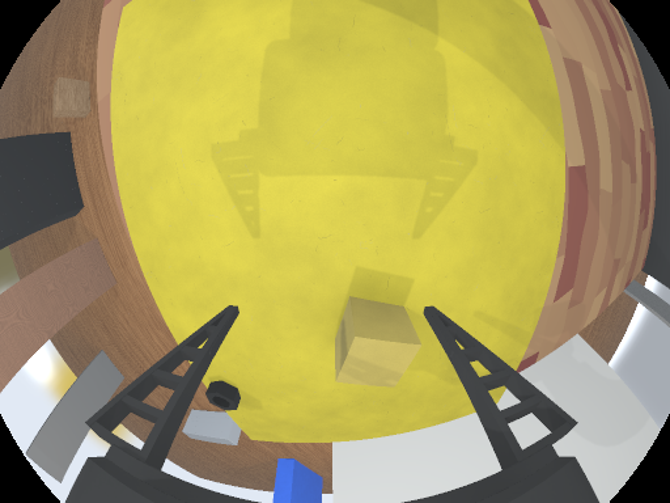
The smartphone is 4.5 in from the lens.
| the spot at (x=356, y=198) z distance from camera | 5 in |
